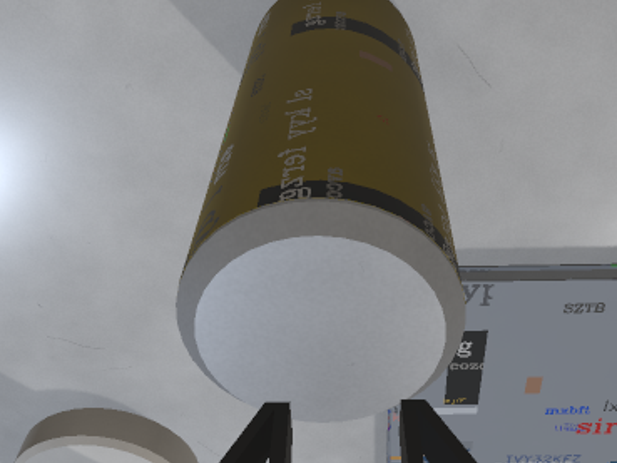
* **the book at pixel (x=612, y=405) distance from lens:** 30.6 cm.
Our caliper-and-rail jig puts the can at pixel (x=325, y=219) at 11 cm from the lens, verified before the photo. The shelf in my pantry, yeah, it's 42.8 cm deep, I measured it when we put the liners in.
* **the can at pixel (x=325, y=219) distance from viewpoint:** 11 cm.
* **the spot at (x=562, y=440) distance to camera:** 30.9 cm.
